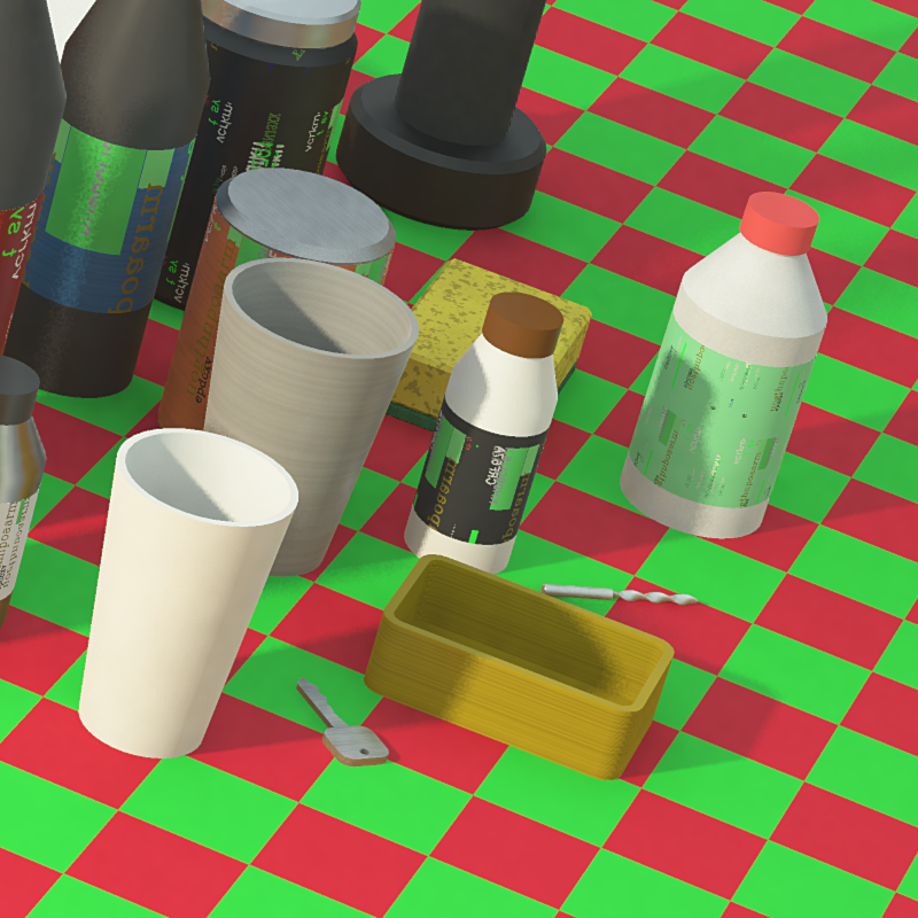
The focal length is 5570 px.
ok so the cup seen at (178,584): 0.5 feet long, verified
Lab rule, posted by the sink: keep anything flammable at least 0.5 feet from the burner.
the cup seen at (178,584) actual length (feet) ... 0.5
